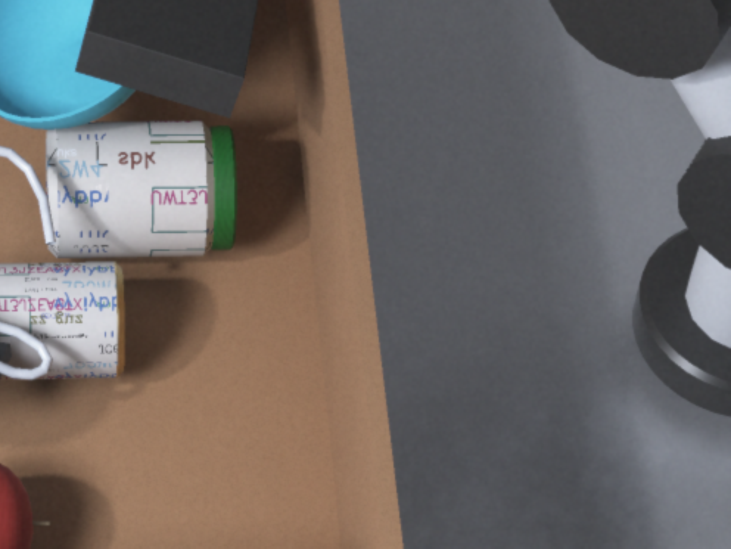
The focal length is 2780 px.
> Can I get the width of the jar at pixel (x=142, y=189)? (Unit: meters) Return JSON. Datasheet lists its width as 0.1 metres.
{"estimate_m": 0.1}
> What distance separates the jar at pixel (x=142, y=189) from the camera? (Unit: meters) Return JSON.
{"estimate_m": 2.05}
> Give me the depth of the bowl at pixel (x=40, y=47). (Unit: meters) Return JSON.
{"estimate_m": 2.14}
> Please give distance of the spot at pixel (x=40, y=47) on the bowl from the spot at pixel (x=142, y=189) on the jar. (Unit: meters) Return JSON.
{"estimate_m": 0.16}
